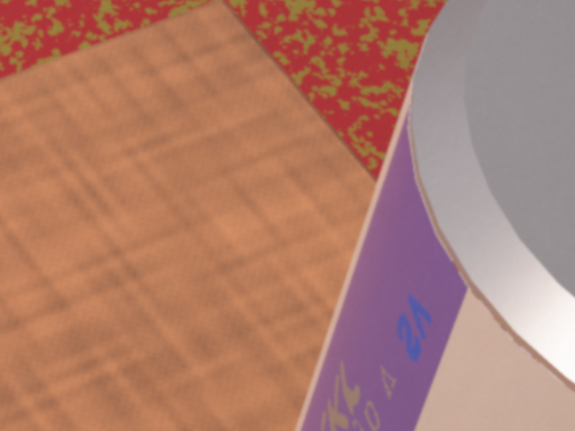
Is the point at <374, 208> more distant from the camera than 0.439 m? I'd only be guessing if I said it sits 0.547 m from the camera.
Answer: No.
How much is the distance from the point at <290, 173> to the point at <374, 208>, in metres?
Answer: Approximately 0.126 m.
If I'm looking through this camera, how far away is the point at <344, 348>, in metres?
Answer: Approximately 0.334 m.
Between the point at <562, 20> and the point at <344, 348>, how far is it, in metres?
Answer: Approximately 0.04 m.
